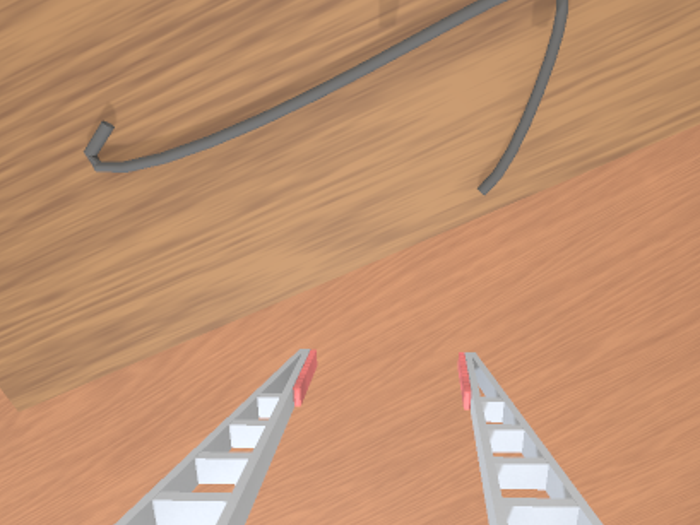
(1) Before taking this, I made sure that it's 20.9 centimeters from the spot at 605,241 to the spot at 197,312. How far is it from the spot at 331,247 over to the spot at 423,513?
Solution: 17.1 centimeters
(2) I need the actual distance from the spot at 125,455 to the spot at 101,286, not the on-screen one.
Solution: 10.2 centimeters
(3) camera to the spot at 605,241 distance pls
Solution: 20.6 centimeters
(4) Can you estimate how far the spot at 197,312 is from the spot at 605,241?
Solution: 20.9 centimeters
